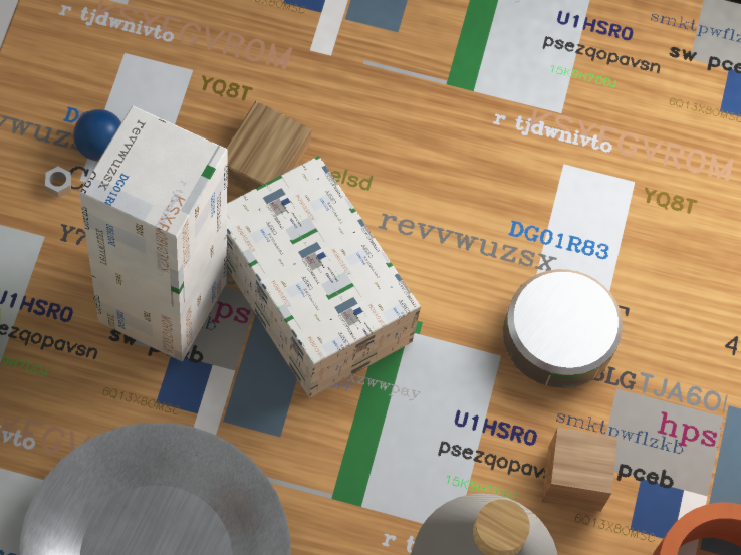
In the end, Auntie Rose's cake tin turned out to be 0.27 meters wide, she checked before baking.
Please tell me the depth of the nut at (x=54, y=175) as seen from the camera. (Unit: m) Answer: 1.51
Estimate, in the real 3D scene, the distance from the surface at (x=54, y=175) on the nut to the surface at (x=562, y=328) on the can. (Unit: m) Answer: 0.41
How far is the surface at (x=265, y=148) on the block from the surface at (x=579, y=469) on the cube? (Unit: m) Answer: 0.35
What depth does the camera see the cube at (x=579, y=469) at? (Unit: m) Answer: 1.39
